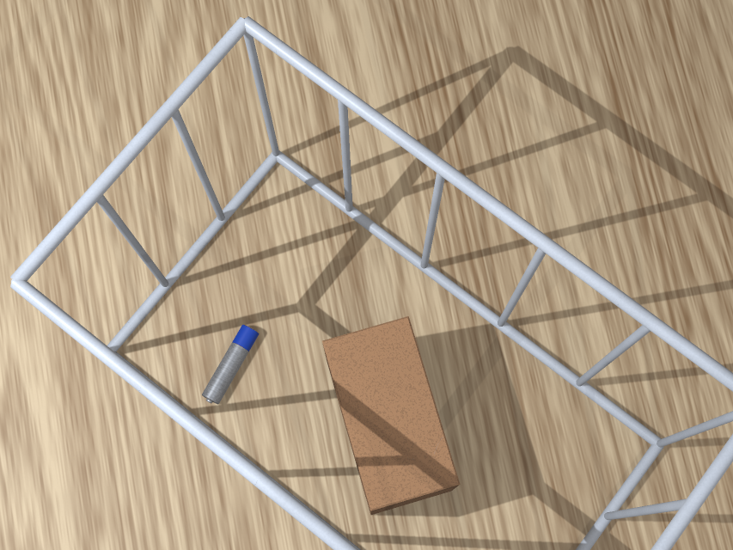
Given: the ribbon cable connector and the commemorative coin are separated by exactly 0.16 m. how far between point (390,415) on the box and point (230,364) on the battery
~0.105 m
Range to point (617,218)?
~0.642 m
